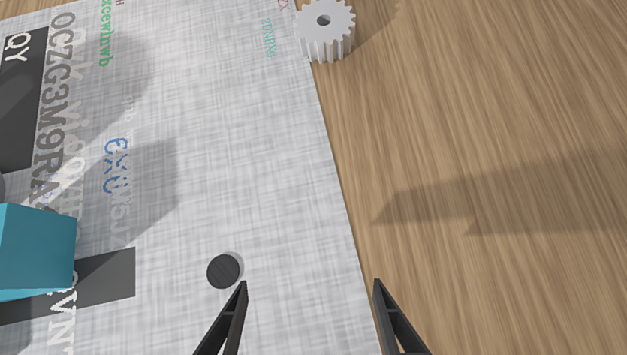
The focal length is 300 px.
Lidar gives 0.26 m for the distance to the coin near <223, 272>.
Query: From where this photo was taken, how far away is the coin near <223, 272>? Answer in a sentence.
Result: The range from the camera to the coin near <223, 272> is 0.26 m.
